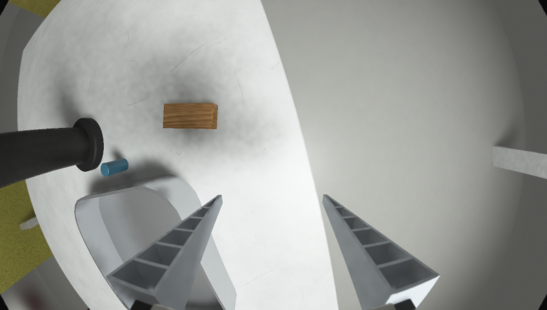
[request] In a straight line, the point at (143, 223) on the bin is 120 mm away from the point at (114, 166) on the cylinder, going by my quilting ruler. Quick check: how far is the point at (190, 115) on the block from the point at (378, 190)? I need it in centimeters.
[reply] 126.7
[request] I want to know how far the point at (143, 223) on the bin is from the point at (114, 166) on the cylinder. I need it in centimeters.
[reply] 12
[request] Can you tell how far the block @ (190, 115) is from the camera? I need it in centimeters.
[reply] 24.1
